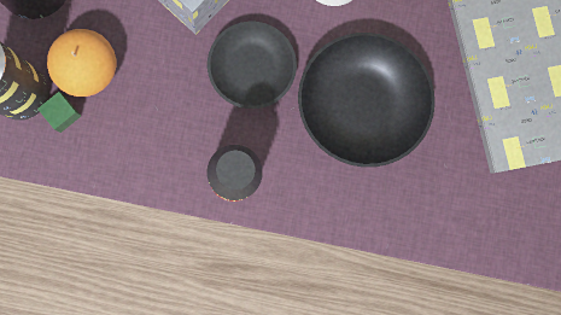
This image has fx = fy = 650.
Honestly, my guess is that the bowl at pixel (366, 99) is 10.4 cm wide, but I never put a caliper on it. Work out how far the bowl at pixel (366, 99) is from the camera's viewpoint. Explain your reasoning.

Physical size: about 12.2 cm
Edges: (298, 100), (433, 100)
Size in pixels = 433 - 298 = 135 px
Distance = focal length * physical size / size in pixels = 650 * 12.2 / 135 = 58.7 cm
